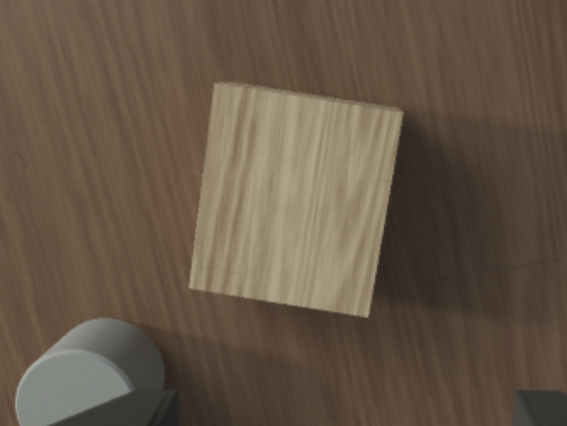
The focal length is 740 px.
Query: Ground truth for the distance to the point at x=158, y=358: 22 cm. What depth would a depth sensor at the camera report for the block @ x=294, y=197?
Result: About 18.5 cm.
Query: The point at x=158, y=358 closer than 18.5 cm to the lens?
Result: No.
